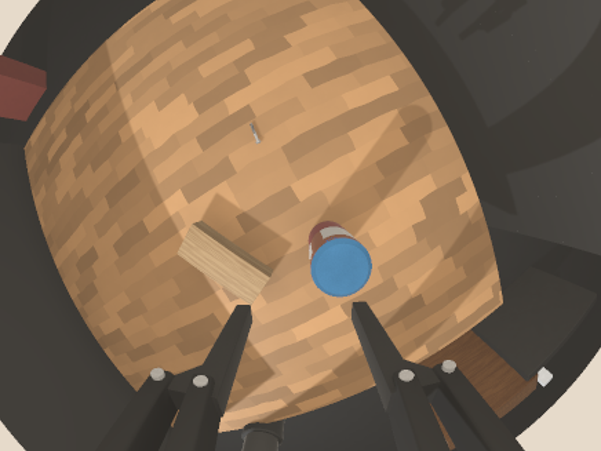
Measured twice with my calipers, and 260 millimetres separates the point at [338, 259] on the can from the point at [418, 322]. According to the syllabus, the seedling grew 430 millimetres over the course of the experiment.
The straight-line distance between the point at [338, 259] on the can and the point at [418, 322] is 260 millimetres.
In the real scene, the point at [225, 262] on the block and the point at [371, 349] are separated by 262 millimetres, point to point.
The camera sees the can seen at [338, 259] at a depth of 199 millimetres.
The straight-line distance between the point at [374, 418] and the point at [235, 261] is 1835 millimetres.
